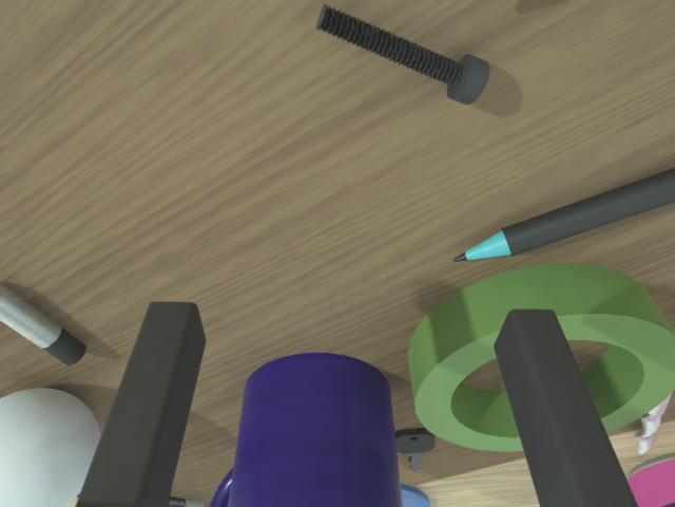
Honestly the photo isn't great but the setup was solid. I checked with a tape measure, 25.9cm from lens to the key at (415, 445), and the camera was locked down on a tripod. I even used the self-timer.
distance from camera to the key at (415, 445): 25.9cm
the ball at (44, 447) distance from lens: 18.7cm
